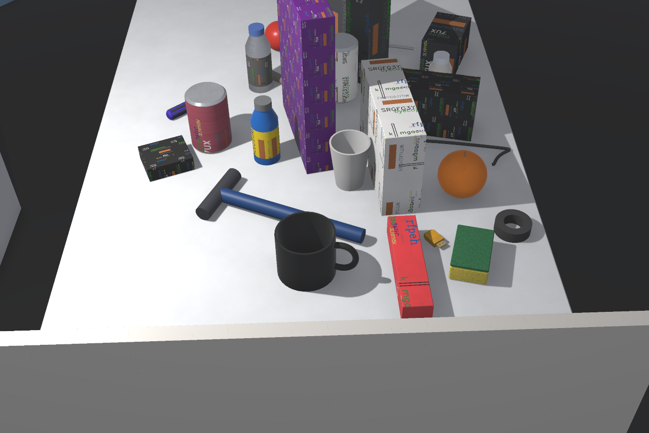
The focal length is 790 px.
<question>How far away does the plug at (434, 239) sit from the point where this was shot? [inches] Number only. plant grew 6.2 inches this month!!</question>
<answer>49.5</answer>
